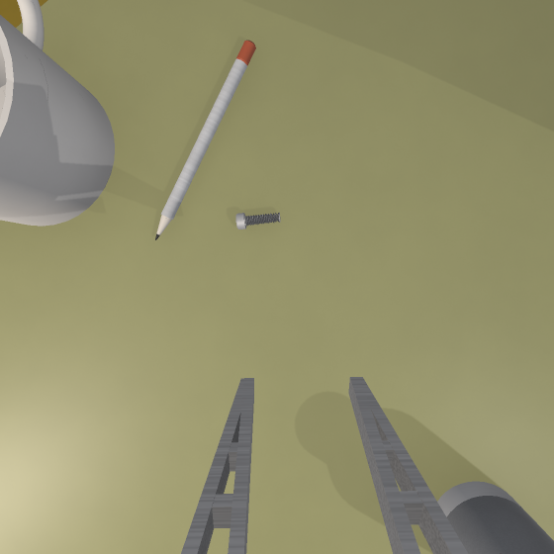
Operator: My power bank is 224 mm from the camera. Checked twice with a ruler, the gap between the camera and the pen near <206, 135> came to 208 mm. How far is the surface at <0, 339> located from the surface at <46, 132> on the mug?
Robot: Straight line: 126 mm.
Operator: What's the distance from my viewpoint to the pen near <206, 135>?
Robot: The stated value is 208 mm.
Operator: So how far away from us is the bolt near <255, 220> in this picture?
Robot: It's 207 mm away.
